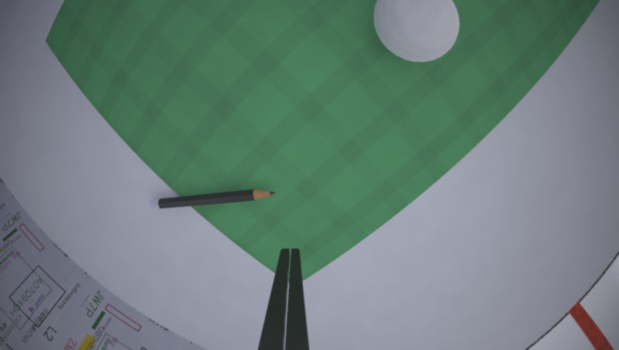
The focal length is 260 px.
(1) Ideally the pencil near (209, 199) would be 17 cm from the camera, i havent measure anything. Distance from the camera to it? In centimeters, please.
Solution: 15.4 cm
